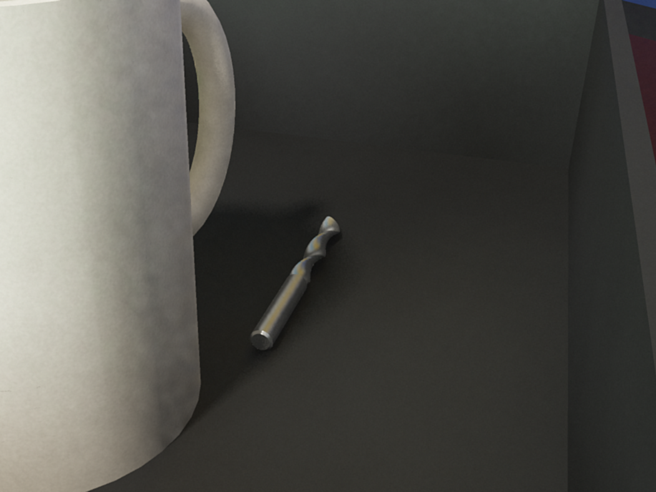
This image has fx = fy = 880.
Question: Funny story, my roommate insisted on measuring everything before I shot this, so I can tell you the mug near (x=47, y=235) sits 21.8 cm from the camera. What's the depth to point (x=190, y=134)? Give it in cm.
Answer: 49.9 cm

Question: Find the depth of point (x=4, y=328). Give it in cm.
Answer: 22.7 cm

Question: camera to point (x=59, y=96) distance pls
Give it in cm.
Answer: 20.4 cm

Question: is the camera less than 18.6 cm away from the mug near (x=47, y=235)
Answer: no

